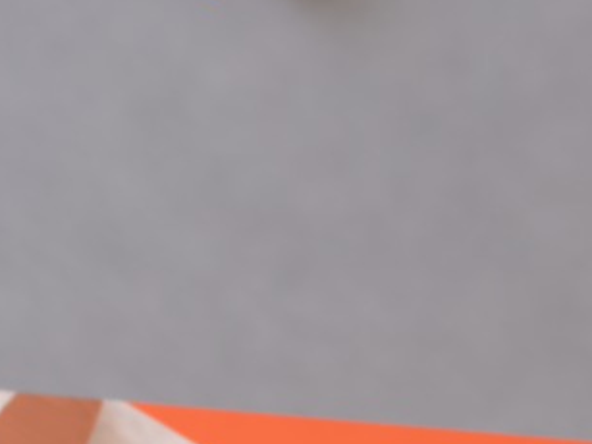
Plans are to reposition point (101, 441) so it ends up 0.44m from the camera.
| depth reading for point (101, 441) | 1.953m |
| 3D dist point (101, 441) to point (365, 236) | 1.678m |
